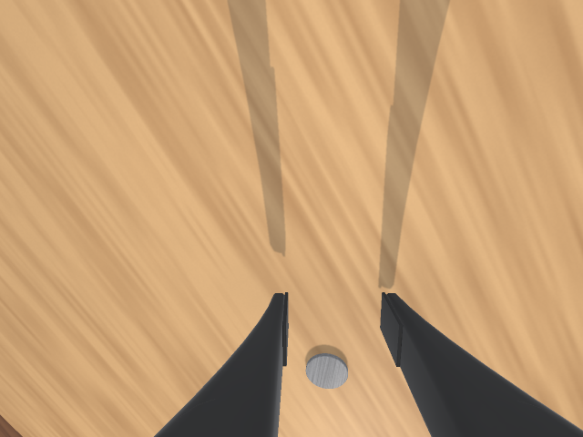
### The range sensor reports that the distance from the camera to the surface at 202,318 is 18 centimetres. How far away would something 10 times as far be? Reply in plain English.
Going by the figure you gave, it's 180 centimetres.

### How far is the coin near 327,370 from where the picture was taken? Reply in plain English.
That's 17.7 centimetres.

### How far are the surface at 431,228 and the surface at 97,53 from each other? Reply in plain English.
15.1 centimetres

